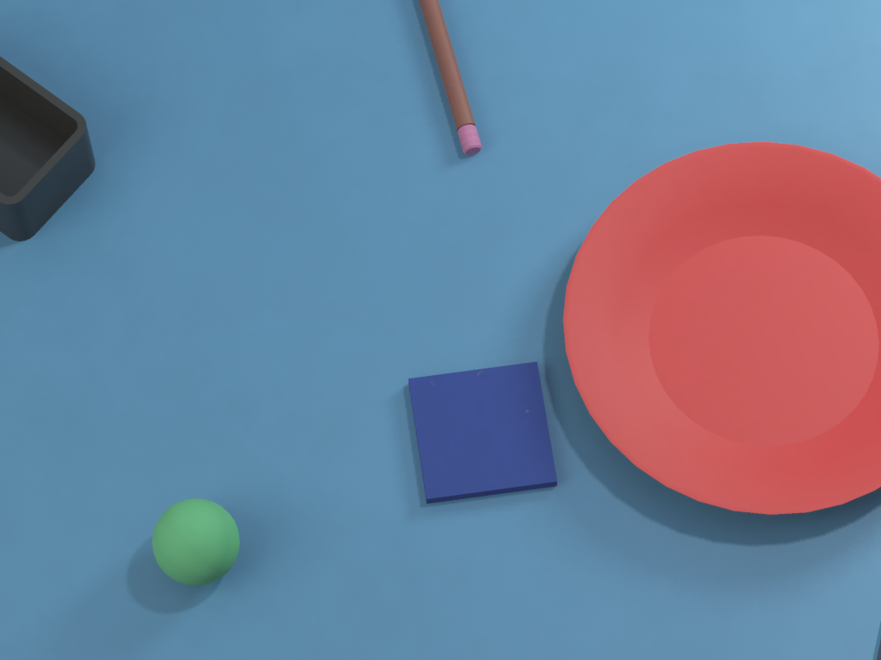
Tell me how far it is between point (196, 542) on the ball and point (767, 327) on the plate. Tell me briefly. Roughly 1 foot in a straight line.
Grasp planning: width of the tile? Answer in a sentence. It measures about 0.2 feet.
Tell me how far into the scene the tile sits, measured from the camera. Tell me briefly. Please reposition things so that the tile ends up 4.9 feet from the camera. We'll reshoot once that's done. Roughly 5.2 feet.
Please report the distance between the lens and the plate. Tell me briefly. About 5.3 feet.
